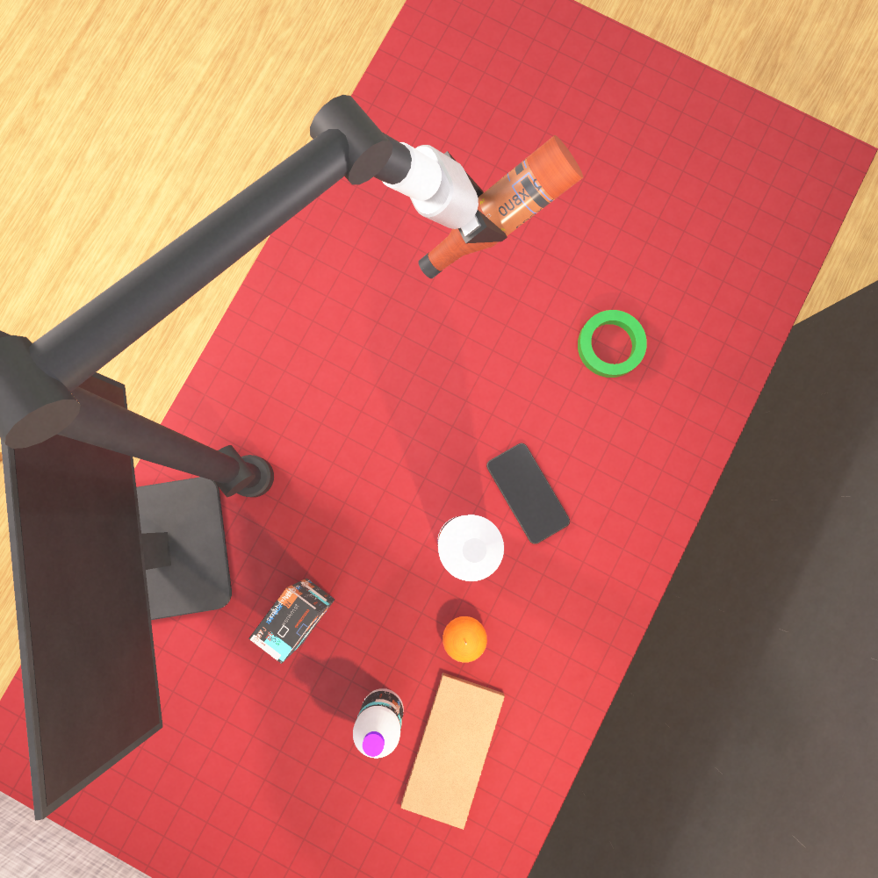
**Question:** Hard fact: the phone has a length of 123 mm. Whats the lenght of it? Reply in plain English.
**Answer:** The longest visible dimension of the phone is 123 mm.

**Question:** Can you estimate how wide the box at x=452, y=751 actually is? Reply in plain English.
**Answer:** The physical width of the box at x=452, y=751 comes out to 81 mm.

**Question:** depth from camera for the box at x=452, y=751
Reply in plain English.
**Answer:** The box at x=452, y=751 sits 871 mm from the camera.

